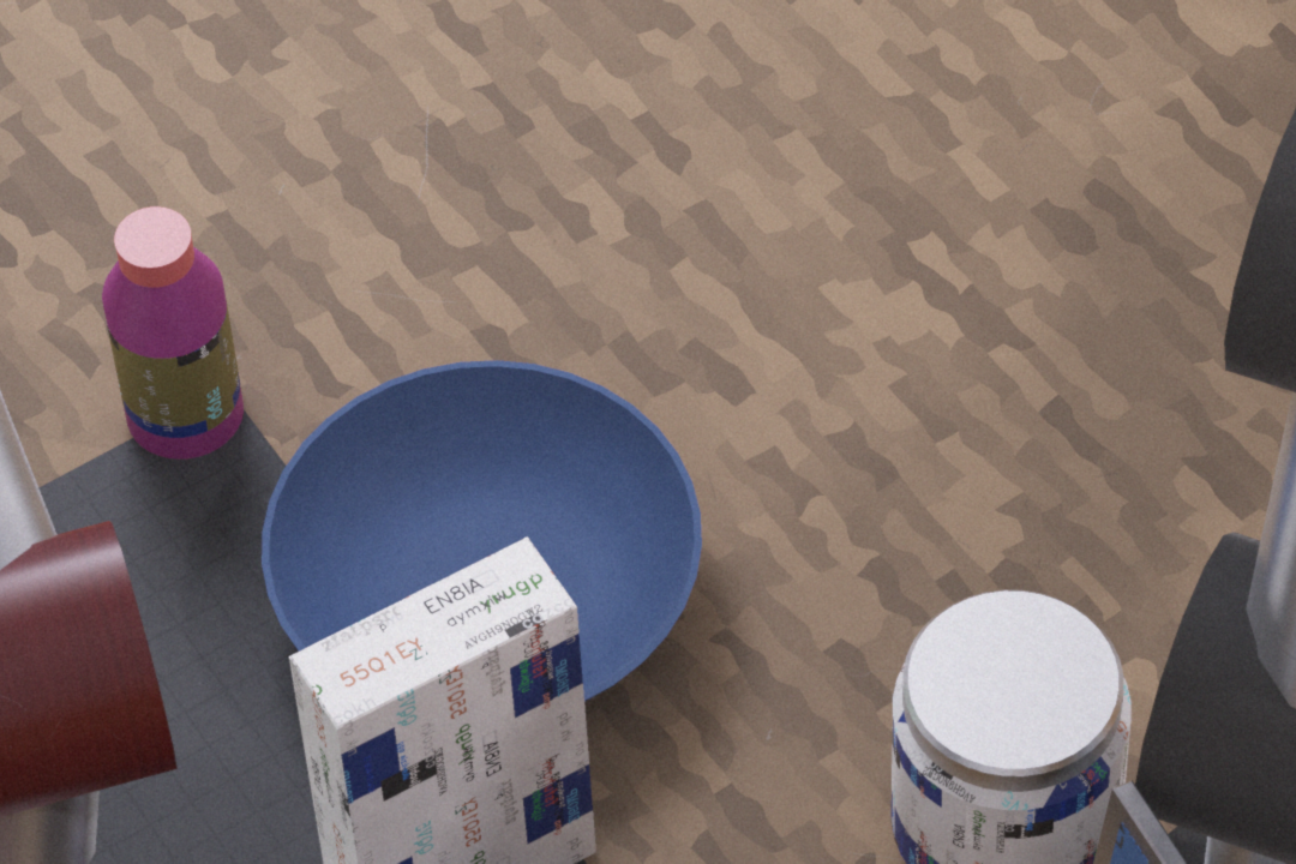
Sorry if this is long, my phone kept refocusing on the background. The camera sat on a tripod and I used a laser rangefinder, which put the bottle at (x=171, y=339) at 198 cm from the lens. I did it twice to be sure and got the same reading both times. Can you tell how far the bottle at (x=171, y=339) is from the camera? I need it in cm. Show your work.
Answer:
Distance ≈ 198.0 cm (from the question)
No estimate is needed, so the answer is 198.0 cm.
